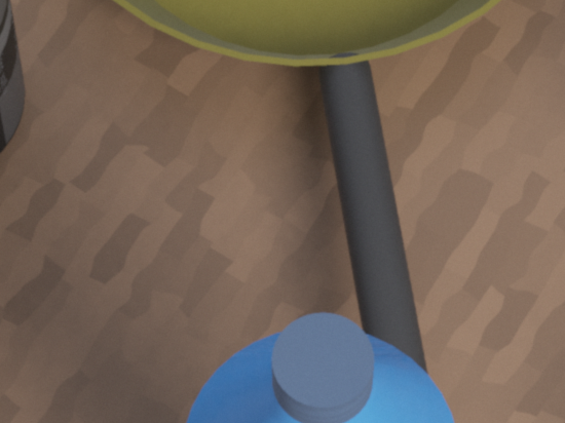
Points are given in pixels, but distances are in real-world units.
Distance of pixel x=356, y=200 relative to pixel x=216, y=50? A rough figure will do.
Close to 0.09 m.
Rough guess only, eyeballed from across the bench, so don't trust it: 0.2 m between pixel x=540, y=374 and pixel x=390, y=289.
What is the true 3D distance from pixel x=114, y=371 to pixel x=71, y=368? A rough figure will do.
That's roughly 0.02 m.
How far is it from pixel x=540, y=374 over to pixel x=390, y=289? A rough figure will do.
The distance is about 0.09 m.
